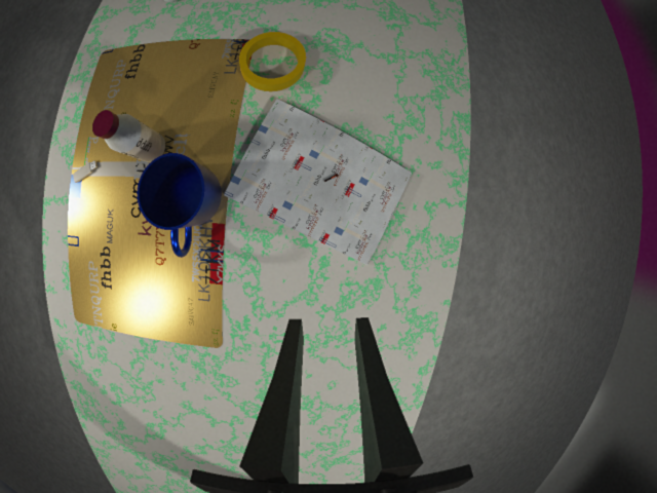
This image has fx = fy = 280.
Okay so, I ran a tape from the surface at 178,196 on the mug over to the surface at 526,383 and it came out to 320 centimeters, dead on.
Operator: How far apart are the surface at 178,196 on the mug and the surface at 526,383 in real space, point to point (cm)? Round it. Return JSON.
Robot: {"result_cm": 320}
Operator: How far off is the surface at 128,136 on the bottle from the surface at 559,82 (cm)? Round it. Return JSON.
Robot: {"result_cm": 338}
